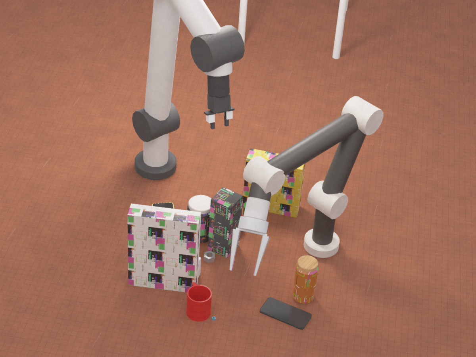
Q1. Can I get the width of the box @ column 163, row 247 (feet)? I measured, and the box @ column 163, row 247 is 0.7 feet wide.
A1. 0.7 feet

